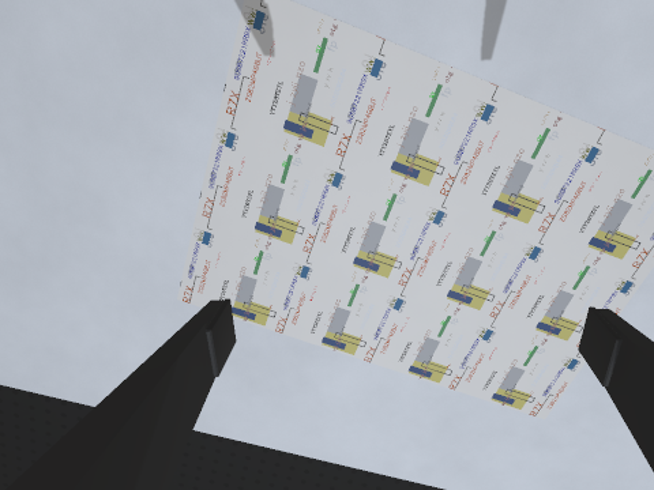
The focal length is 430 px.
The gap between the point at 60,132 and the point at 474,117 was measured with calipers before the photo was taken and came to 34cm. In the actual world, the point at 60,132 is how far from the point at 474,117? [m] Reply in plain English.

Straight-line distance, the point at 60,132 to the point at 474,117: 0.34 meters.

